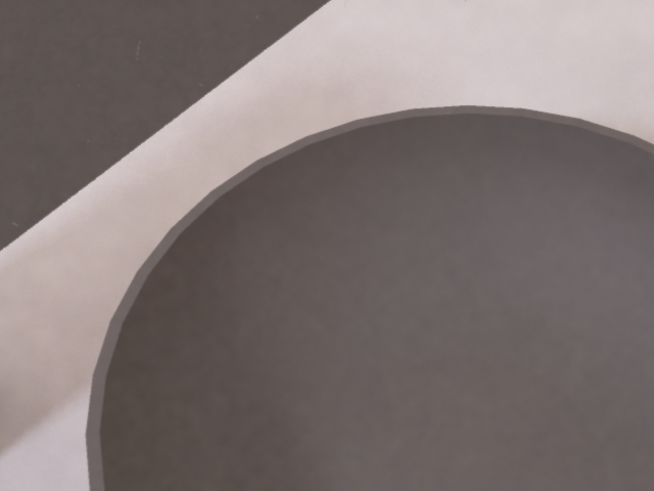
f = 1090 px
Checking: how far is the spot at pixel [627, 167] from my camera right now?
The depth is 277 millimetres.
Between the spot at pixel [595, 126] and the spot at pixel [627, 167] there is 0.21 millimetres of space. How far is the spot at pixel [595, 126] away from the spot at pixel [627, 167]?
That 0.21 millimetres doesn't fit this picture. I'd estimate 13 millimetres.
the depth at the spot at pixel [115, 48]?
Its depth is about 1495 millimetres.
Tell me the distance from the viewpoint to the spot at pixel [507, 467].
I'd say 266 millimetres.
